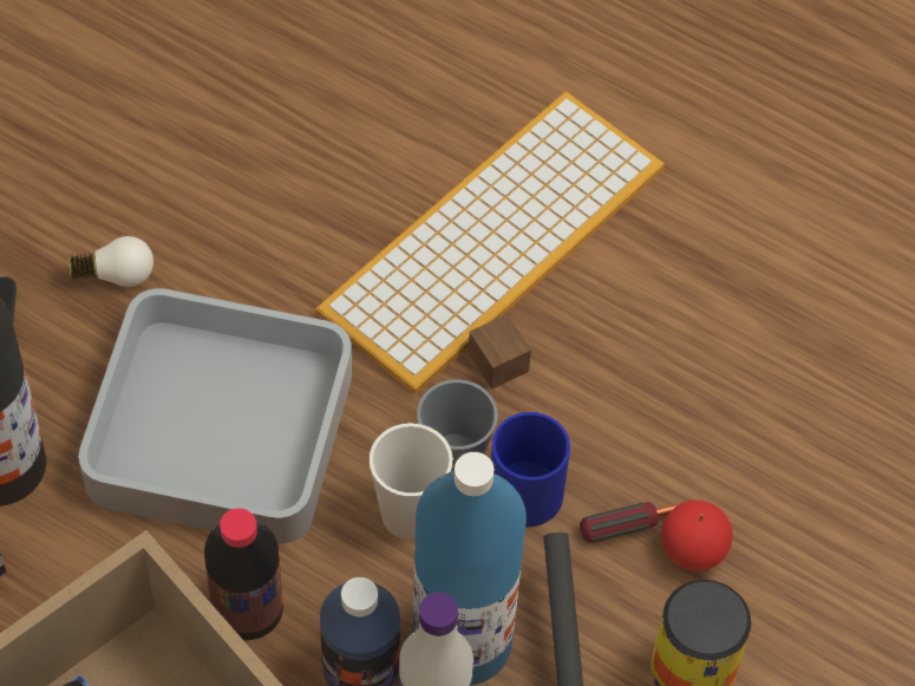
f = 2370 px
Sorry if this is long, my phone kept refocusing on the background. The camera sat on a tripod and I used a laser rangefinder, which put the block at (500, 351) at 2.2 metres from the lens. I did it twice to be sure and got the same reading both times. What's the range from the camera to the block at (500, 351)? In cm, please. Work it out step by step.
Distance = 220.0 cm (your figure)
There's nothing to calculate: the depth is 220.0 cm.
